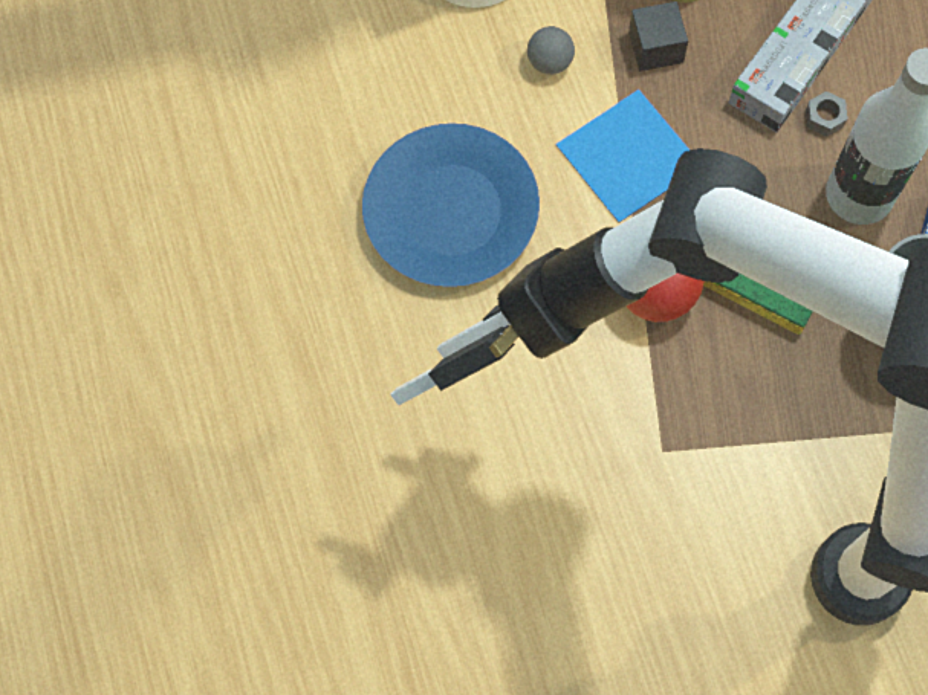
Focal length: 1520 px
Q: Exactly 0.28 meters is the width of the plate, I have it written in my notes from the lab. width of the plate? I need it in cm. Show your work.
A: Real size ~ 28.0 cm (from the question)
There's nothing to calculate: the width is 28.0 cm.
